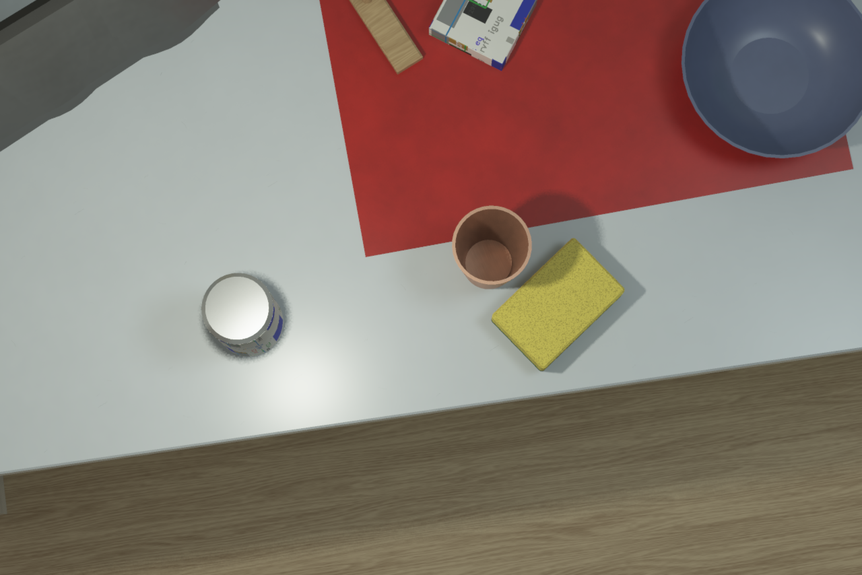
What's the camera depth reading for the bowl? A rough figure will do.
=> The depth is 187 cm.
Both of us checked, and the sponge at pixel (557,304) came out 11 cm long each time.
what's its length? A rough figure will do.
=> You said it's 11 cm.
